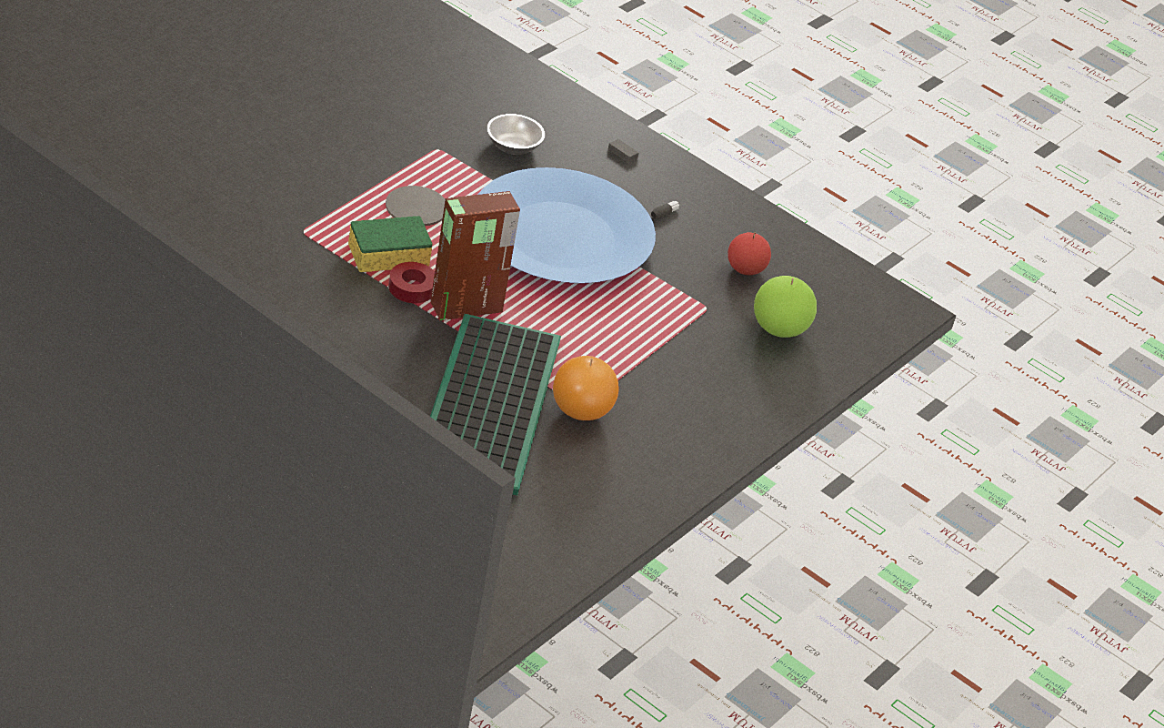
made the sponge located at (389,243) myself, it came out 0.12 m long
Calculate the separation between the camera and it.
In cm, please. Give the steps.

True span = 12.0 cm, as given
Edge pixels: (349, 247), (430, 240)
Span in pixels = √((430 − 349)² + (247 − 240)²) = 81 px
Focal length ≈ 2290 px
Depth = focal length × true span / span in pixels = 2290 × 12.0 / 81 = 339.3 cm
